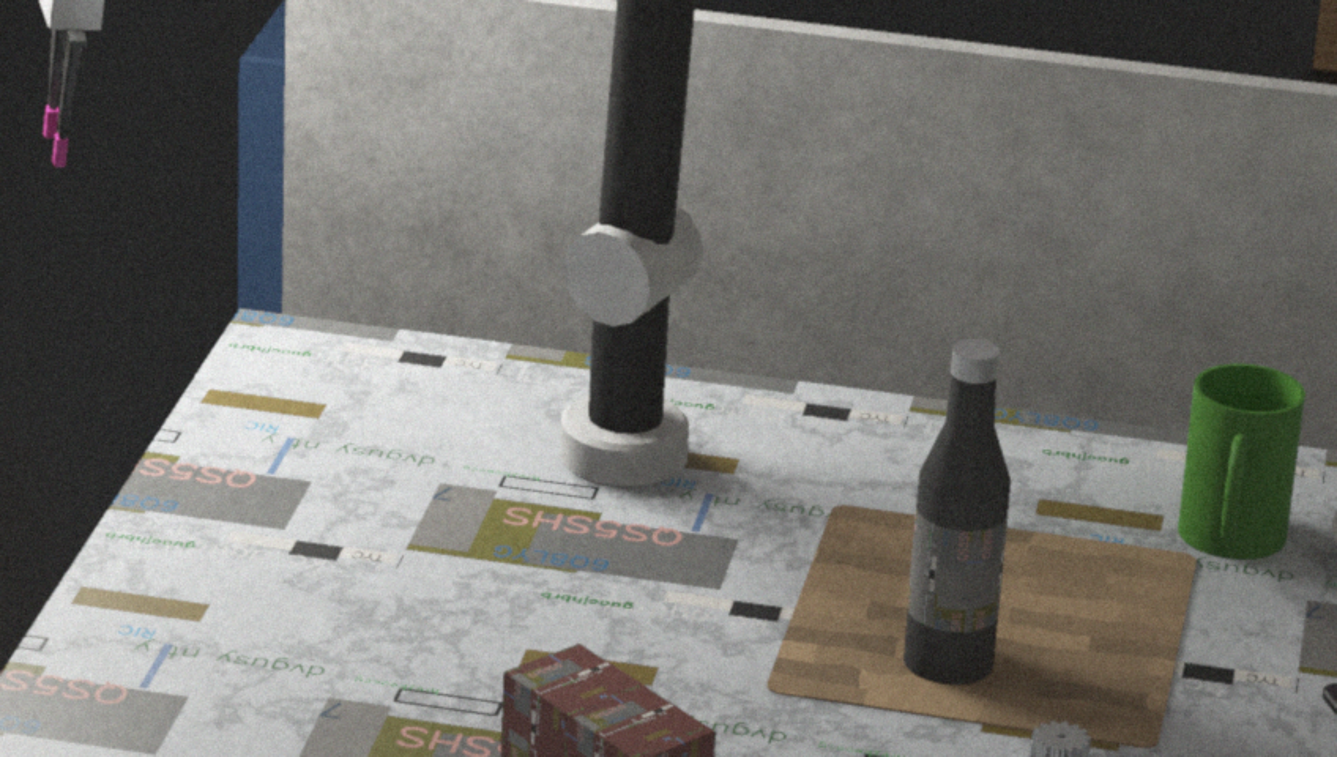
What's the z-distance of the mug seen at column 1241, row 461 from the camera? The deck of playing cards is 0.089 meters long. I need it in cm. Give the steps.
Physical span ≈ 13.8 cm
Edges: (1230, 559), (1252, 364)
Span in the image = √((1252 - 1230)² + (559 - 364)²) = 196 px
Focal length ≈ 4420 px
Depth = focal length × physical span / span in the image = 4420 × 13.8 / 196 = 311.2 cm
